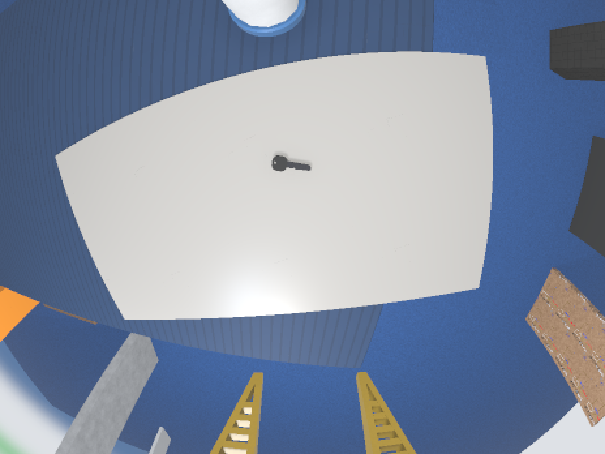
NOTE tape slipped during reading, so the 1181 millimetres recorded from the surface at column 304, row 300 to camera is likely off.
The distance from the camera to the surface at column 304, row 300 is 414 millimetres.
